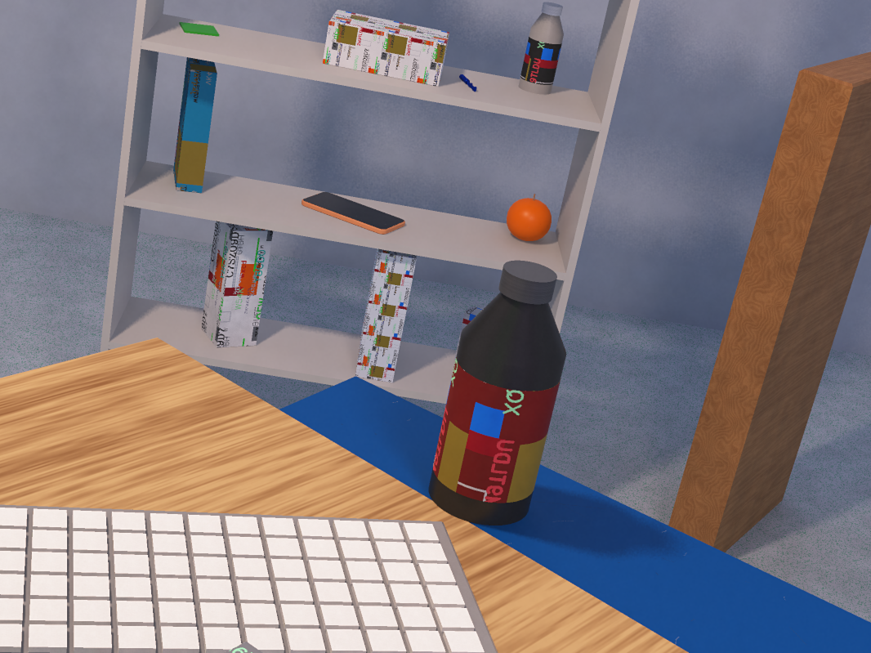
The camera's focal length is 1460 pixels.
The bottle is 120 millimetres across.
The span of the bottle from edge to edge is 120 millimetres.
